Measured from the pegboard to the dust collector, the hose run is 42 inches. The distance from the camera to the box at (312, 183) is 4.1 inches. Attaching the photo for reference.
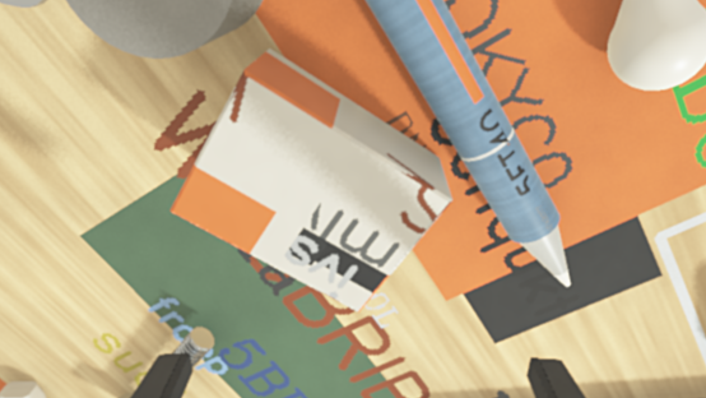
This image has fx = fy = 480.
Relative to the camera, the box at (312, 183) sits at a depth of 4.1 inches.
